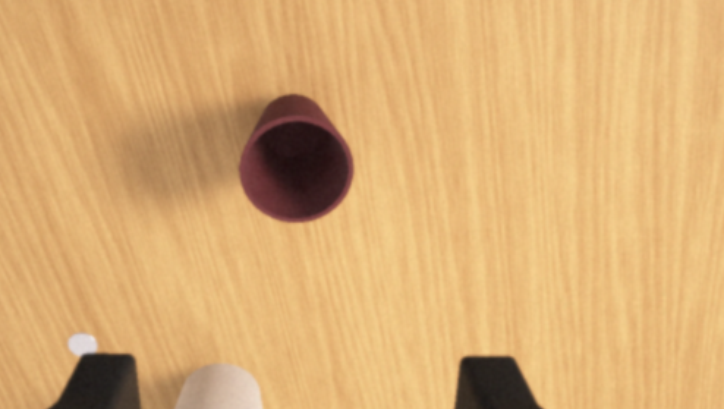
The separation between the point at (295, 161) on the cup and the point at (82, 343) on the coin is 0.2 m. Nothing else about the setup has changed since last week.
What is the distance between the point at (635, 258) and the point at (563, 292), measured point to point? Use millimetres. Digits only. 51
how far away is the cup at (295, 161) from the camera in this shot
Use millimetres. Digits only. 400
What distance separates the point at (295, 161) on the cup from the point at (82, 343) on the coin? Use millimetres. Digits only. 200
